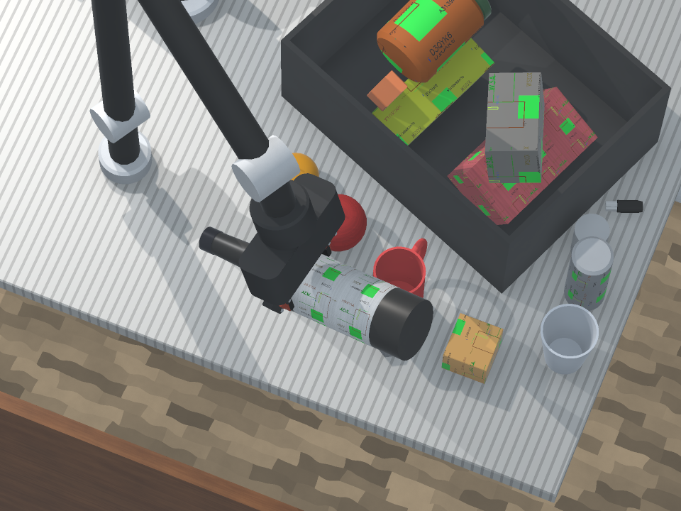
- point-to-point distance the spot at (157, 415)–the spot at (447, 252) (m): 0.99
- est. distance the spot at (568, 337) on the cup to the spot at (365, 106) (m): 0.42
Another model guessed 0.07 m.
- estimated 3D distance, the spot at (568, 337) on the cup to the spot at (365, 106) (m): 0.42
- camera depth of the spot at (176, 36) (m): 3.67
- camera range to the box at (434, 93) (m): 4.26
